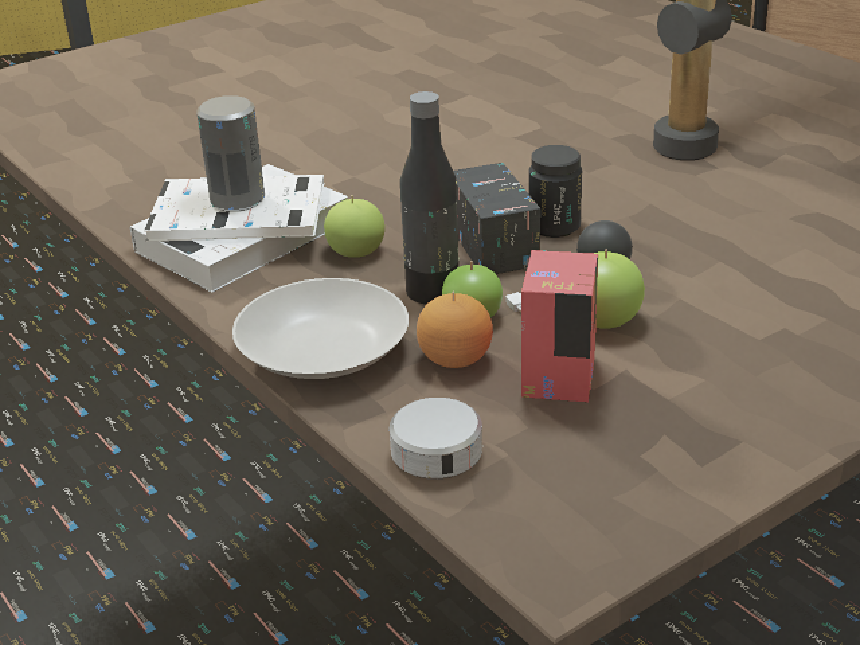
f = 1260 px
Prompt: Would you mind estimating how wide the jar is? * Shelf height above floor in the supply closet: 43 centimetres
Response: 6 centimetres.

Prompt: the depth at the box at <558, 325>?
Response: 118.2 centimetres.

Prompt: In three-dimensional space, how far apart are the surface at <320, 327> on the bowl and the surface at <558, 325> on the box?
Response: 29.1 centimetres.

